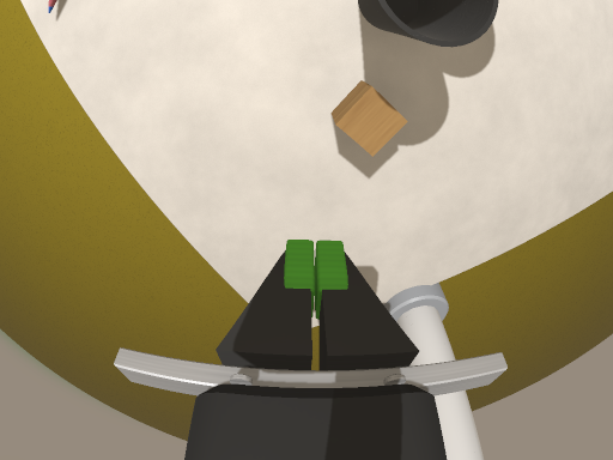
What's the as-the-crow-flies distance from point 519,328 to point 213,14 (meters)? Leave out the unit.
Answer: 2.351
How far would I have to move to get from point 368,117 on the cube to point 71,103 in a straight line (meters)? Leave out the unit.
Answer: 1.084
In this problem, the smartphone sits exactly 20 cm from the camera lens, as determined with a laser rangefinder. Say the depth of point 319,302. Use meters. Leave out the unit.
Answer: 0.082
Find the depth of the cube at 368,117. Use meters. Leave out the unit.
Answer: 0.175
